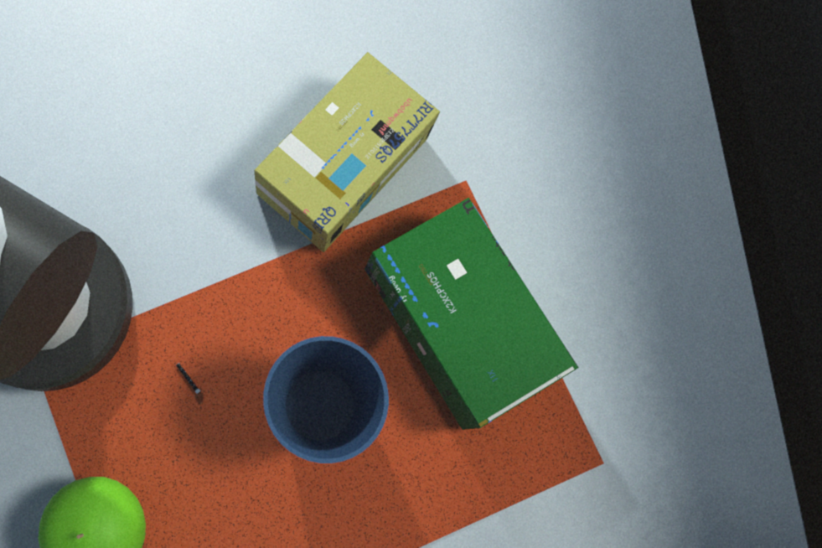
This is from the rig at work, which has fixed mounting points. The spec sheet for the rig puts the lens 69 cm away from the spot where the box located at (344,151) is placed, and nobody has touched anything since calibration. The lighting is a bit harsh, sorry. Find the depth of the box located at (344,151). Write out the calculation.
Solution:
Depth = 69.0 cm (your figure)
Answer: 69.0 cm
